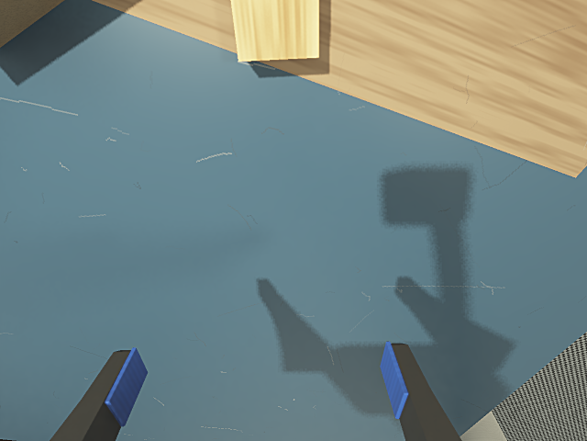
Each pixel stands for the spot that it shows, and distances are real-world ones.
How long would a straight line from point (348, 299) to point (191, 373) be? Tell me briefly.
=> I get 17.2 centimetres.
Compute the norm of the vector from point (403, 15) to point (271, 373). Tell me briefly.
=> Roughly 28.1 centimetres.
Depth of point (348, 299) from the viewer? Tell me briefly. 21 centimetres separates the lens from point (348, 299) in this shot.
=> Depth: 21 centimetres.
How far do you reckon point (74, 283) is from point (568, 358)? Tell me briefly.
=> 209.2 centimetres
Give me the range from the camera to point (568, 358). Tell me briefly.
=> The camera is 144.1 centimetres from point (568, 358).
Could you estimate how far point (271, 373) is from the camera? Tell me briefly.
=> It's 26.3 centimetres away.
